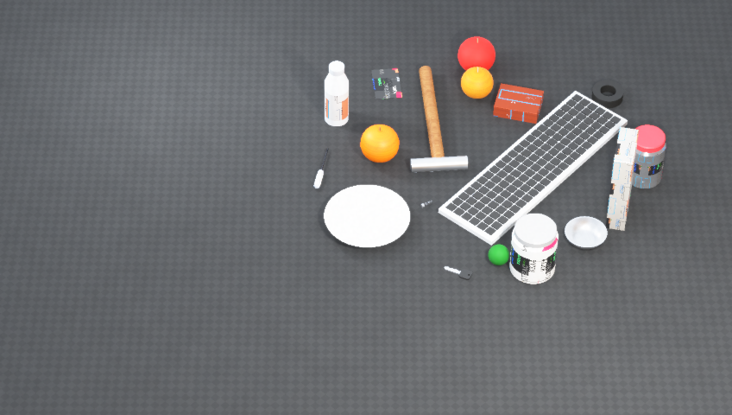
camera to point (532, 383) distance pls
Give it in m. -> Roughly 4.33 m.
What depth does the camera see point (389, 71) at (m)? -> Roughly 4.89 m.
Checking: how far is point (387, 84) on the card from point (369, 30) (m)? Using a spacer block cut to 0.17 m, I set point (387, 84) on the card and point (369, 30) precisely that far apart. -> 0.17 m.
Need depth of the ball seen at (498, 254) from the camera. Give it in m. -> Roughly 4.63 m.
